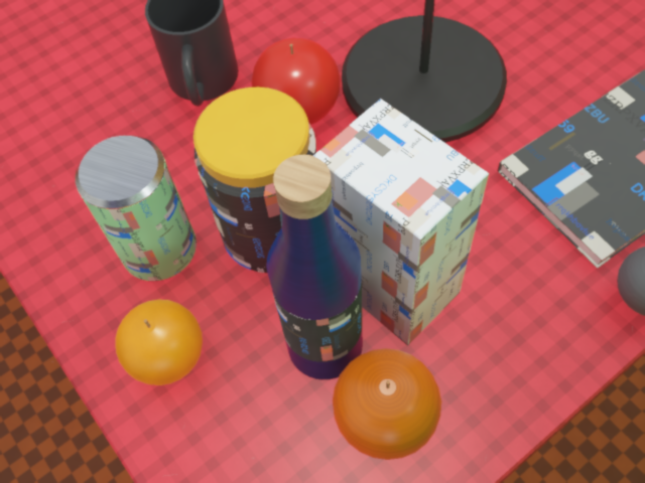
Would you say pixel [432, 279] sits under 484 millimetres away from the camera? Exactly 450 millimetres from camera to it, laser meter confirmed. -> yep
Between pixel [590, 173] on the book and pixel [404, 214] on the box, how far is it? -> 238 millimetres
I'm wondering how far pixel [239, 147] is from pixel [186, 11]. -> 232 millimetres
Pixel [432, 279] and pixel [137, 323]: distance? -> 192 millimetres
